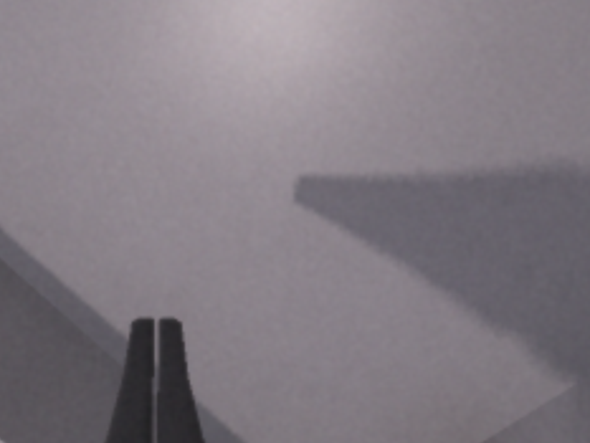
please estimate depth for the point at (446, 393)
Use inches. around 6.8 in
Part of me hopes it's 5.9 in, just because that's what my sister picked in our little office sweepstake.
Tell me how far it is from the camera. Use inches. around 6.8 in
